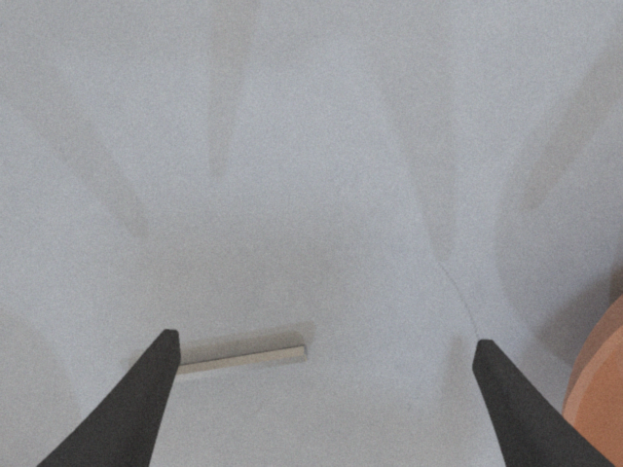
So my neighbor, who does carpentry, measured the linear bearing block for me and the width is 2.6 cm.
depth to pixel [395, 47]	11 cm
